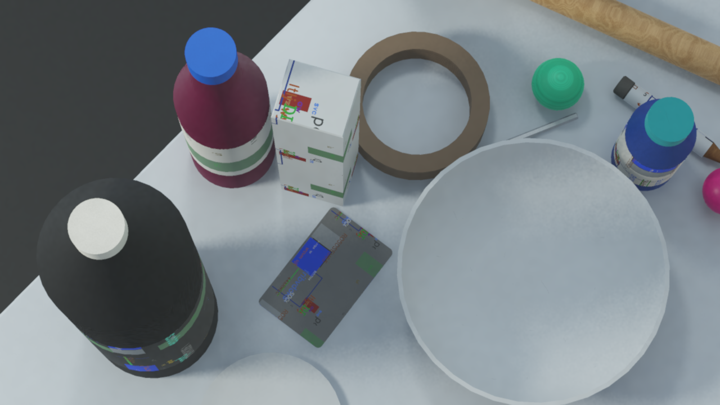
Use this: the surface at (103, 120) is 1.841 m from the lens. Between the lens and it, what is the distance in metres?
1.841 m.
